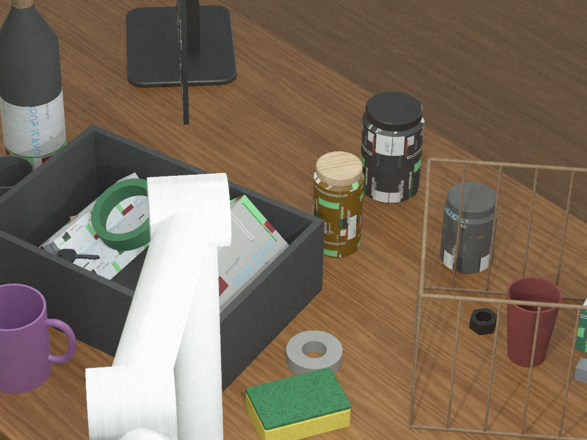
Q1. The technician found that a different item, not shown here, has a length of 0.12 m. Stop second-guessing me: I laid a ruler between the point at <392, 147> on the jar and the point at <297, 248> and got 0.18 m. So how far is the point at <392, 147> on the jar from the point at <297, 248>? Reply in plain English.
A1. Straight-line distance, the point at <392, 147> on the jar to the point at <297, 248>: 0.18 m.

